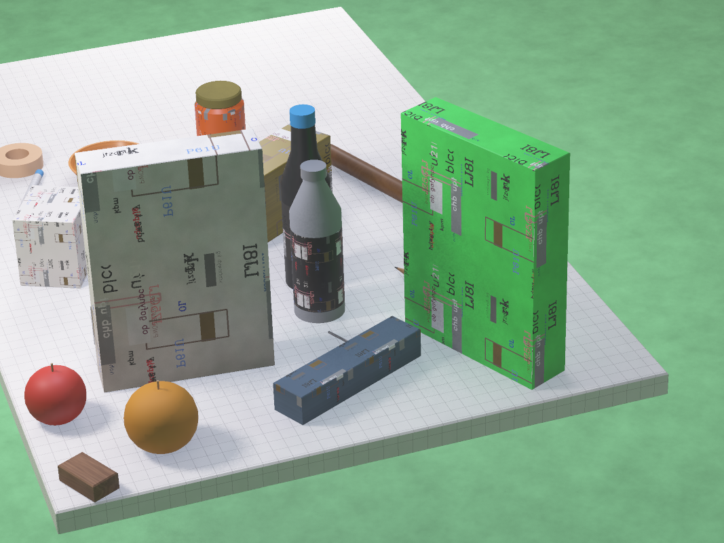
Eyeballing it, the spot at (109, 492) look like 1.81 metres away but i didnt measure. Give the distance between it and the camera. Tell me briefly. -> 2.23 metres from the camera.
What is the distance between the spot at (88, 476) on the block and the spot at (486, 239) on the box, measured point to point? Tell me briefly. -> approx 0.5 metres
